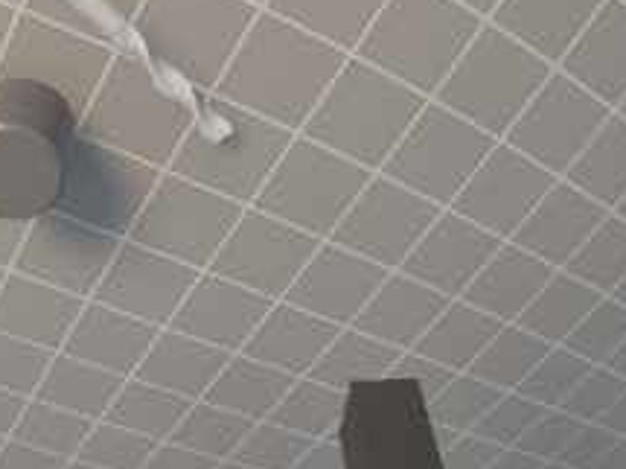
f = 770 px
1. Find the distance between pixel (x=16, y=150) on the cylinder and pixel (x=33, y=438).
Around 155 mm.
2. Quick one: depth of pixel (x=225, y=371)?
Around 280 mm.
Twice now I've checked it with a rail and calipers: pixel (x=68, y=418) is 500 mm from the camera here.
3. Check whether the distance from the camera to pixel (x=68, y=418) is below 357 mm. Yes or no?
No.
